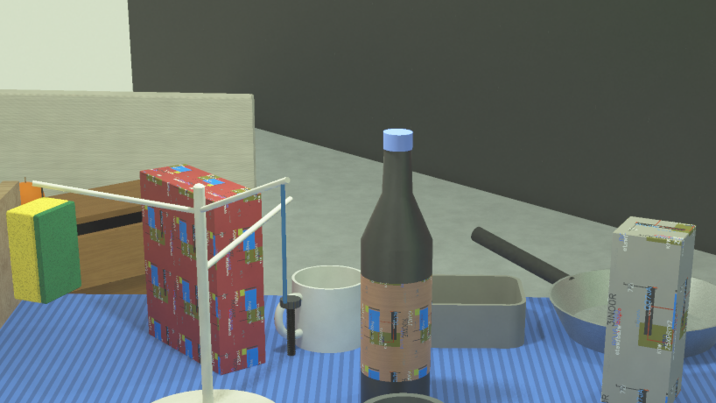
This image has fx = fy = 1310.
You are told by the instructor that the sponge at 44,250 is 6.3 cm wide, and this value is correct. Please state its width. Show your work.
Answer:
Real size ≈ 6.3 cm, as given
Answer: 6.3 cm
